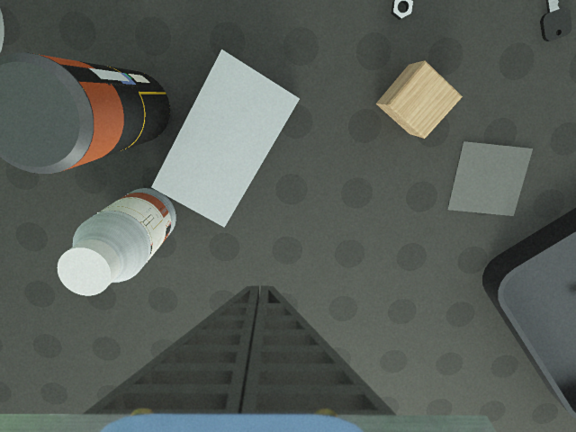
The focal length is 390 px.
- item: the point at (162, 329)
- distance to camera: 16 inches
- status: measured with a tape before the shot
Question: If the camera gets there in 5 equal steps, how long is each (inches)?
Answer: It works out to 3.2 inches.

